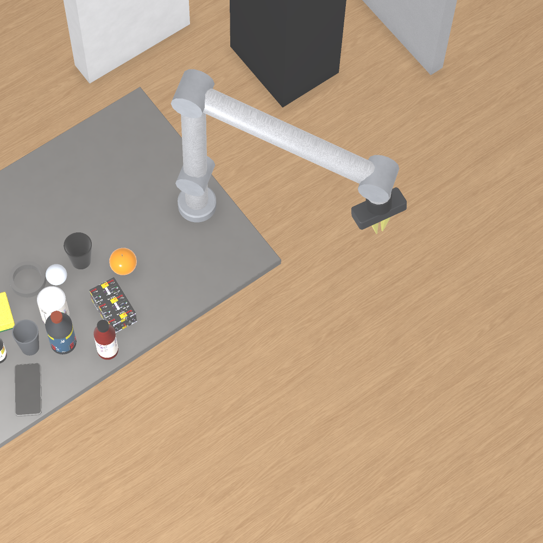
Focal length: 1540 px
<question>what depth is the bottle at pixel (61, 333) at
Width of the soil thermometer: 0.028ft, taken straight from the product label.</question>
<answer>12.9ft</answer>
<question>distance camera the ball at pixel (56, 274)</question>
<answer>13.4ft</answer>
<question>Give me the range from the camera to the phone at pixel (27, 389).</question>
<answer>13.1ft</answer>
